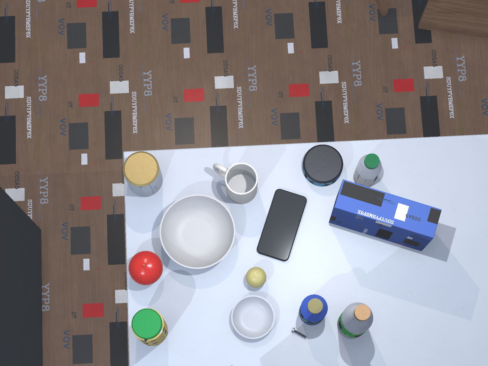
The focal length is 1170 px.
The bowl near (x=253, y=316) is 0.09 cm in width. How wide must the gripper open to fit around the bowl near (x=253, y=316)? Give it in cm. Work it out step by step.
0.09 cm can't be right, so I'll go by the picture.
Distance ≈ 241.7 cm
Edges: (231, 317), (274, 317)
Size in pixels = 274 - 231 = 43 px
True size = distance * size in pixels / focal length = 241.7 * 43 / 1170 = 8.9 cm
